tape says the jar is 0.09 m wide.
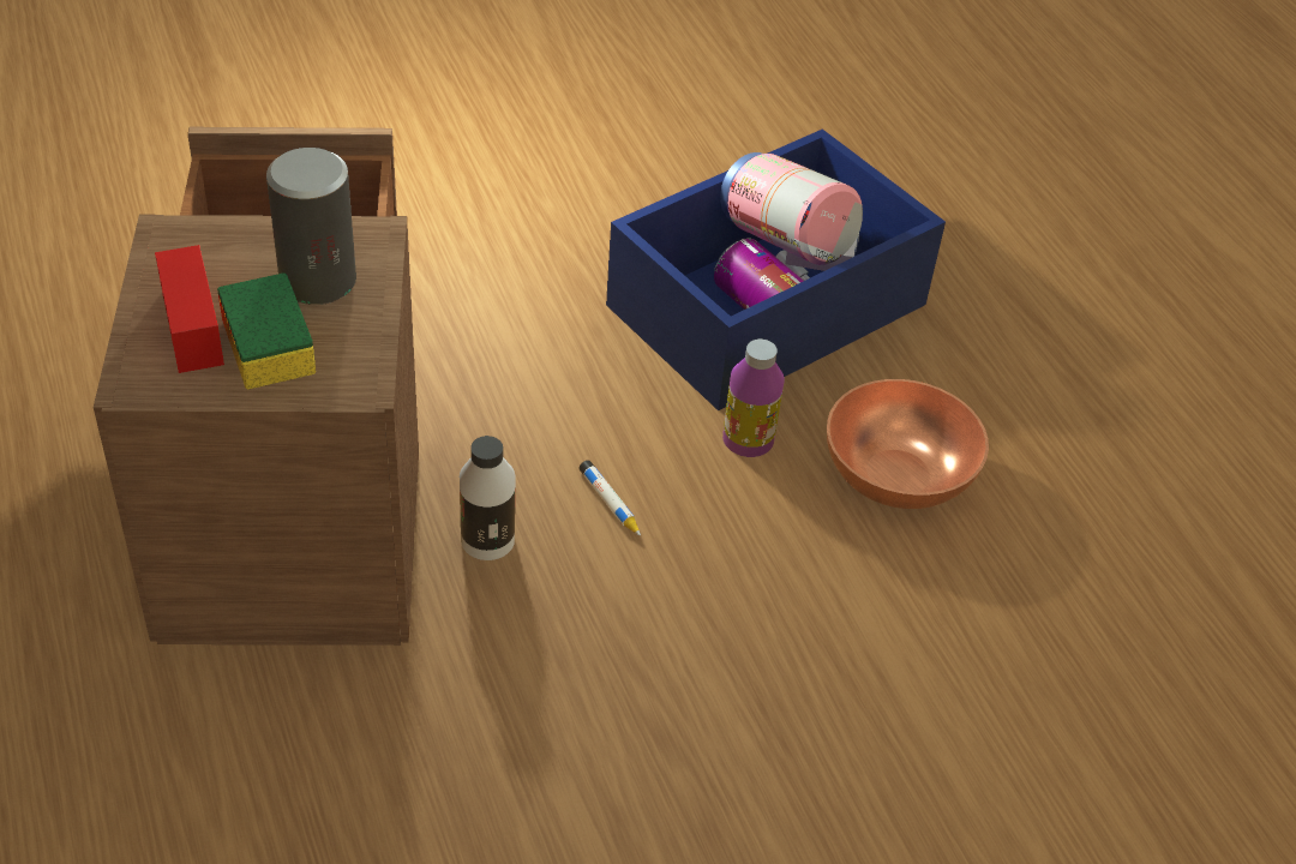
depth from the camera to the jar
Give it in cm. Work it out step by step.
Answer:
Physical size = 9.0 cm (your figure)
Edges: (773, 244), (808, 169)
Apparent size = sqrt((808 - 773)^2 + (244 - 169)^2) = 83 px
Focal length ≈ 1720 px
Distance from the camera = focal length * physical size / apparent size = 1720 * 9.0 / 83 = 186.5 cm
